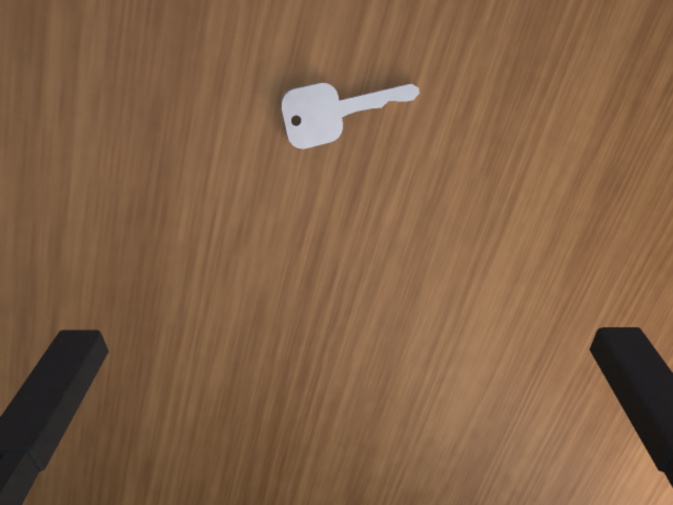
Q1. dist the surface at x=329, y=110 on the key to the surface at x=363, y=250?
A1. About 6cm

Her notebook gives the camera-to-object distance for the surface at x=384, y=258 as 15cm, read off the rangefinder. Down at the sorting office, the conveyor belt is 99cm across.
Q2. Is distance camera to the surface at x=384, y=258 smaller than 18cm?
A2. Yes

